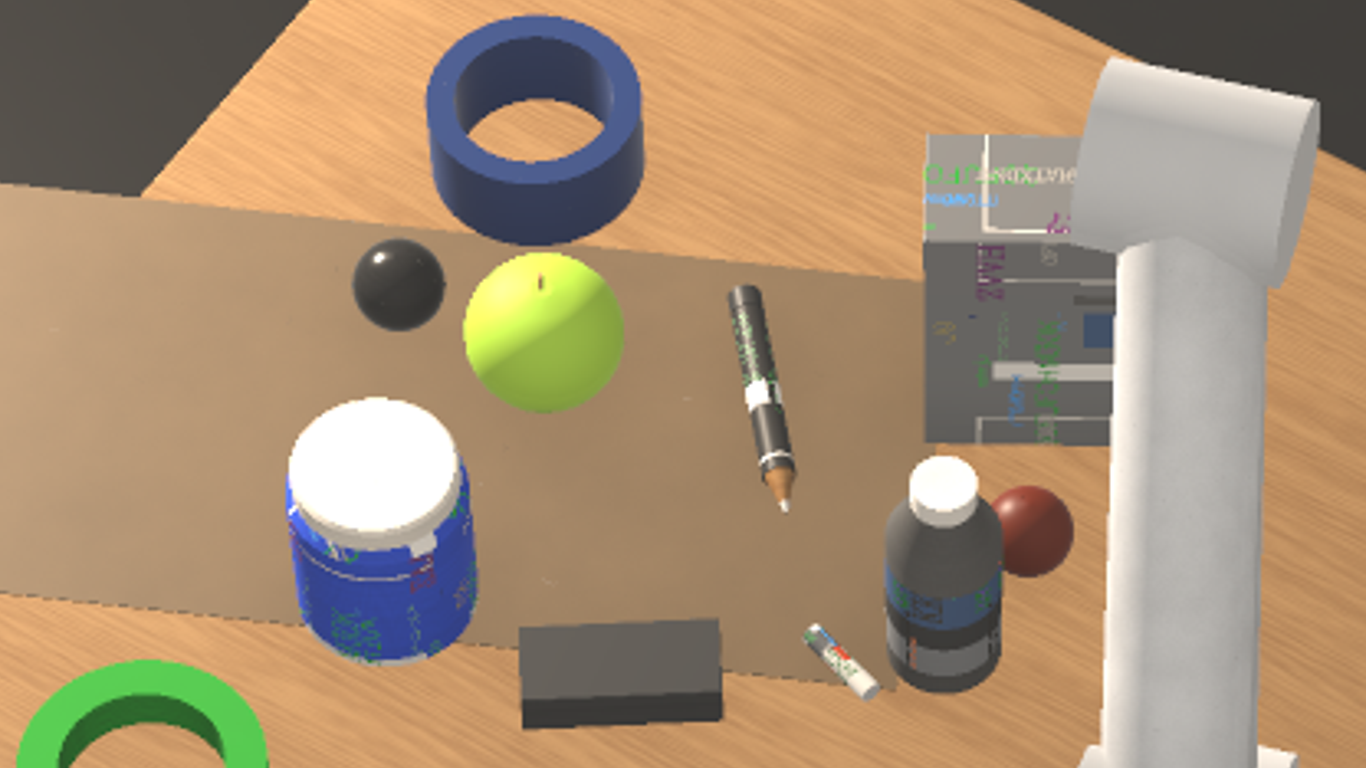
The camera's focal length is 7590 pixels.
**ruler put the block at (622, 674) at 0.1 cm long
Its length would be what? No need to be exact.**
That 0.1 cm doesn't fit this picture. I'd estimate 0.1 metres.

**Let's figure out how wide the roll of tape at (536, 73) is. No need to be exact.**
0.1 metres.

